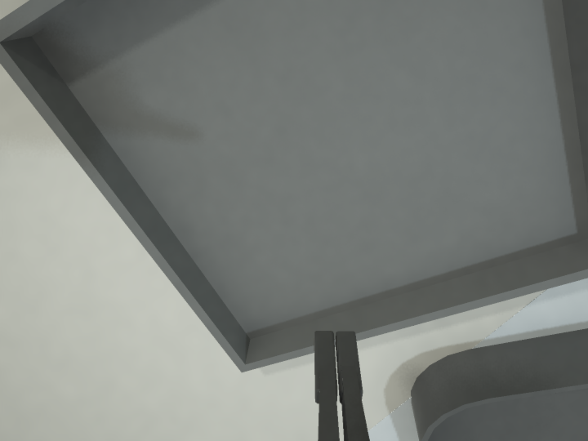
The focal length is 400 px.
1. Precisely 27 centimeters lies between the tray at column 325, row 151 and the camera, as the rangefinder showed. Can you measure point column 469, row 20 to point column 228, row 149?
I get 16.4 centimeters.
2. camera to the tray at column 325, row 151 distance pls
The answer is 27 centimeters.
